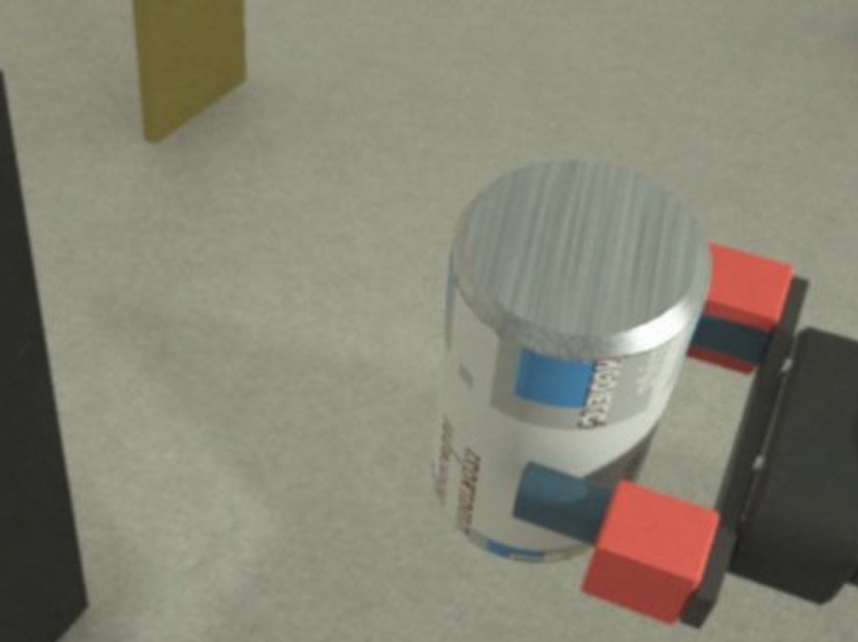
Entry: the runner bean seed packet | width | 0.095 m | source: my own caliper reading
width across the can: 0.064 m.
